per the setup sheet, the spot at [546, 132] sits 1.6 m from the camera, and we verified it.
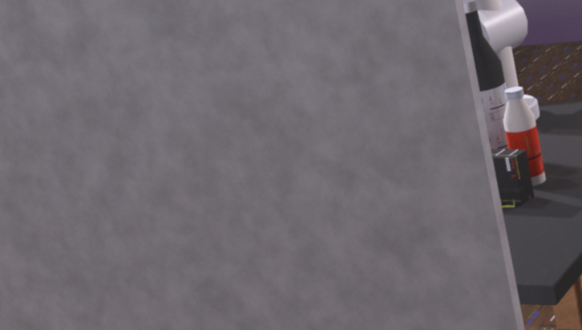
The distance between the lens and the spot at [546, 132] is 1.6 m.
